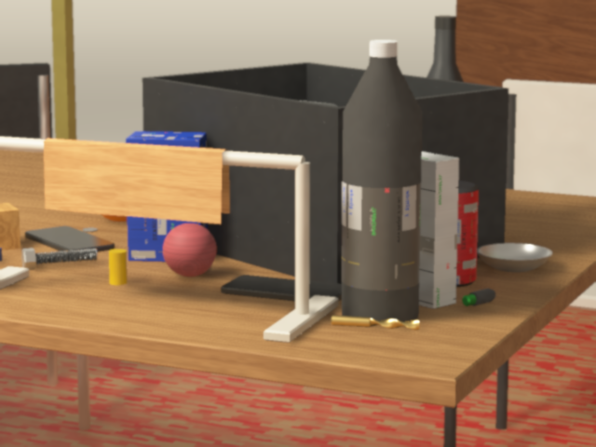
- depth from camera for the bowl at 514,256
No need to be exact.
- Approx. 7 feet
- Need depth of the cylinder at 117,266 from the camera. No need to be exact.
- Approx. 6 feet
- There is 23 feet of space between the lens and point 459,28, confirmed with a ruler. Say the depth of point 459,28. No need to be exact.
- 23 feet
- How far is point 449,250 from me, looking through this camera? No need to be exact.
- Approx. 6 feet
